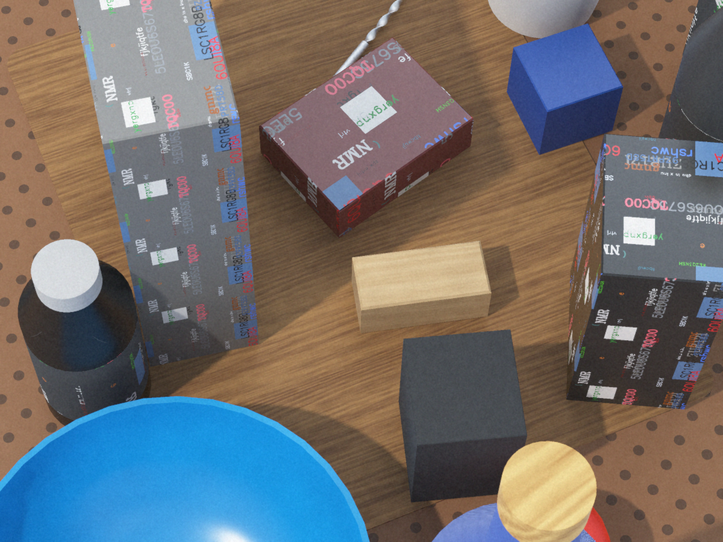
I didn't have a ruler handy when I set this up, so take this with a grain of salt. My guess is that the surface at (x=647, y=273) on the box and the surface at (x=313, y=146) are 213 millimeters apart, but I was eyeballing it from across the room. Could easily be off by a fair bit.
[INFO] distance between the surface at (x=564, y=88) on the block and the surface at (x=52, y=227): 279 millimeters
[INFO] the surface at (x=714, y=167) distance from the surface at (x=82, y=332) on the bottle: 295 millimeters
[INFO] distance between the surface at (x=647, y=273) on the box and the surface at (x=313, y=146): 225 millimeters
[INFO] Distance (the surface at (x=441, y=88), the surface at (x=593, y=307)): 195 millimeters
